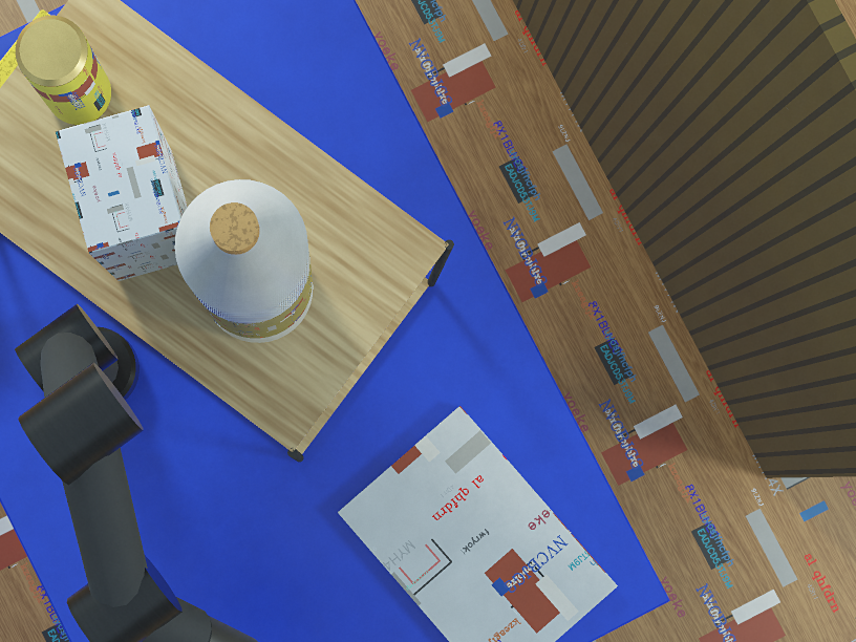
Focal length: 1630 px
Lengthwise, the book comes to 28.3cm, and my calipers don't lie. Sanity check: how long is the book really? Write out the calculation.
Real size = 28.3 cm (given)
There's nothing to calculate: the length is 28.3 cm.
